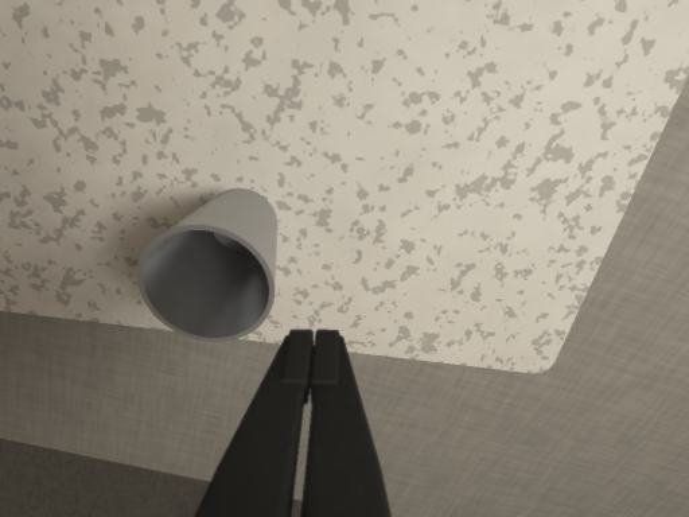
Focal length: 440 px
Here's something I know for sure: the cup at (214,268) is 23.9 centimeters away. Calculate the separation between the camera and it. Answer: 23.9 centimeters
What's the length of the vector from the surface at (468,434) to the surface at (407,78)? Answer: 26.1 centimeters
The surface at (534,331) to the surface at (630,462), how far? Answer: 16.4 centimeters
